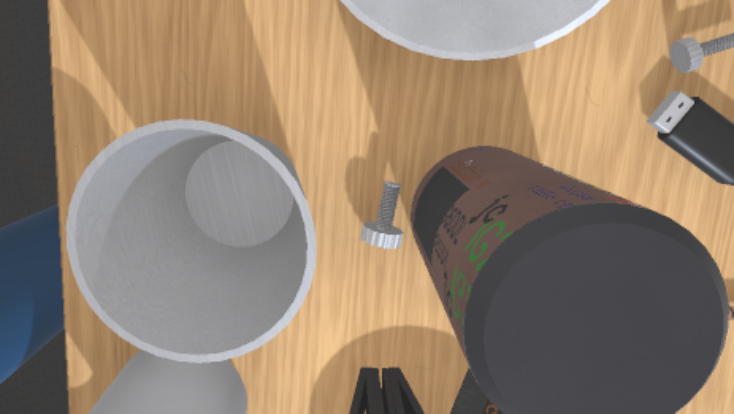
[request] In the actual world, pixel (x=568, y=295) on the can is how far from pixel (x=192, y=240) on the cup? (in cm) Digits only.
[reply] 16.6
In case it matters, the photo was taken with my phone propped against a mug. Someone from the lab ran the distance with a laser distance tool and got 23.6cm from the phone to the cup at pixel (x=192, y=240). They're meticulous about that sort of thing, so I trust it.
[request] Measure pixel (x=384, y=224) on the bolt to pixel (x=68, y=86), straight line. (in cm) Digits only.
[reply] 16.3
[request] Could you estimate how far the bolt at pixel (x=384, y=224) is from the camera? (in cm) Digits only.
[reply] 24.1
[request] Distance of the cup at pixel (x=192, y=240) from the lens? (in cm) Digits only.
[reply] 23.6
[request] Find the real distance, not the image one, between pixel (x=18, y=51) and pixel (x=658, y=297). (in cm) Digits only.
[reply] 128.2
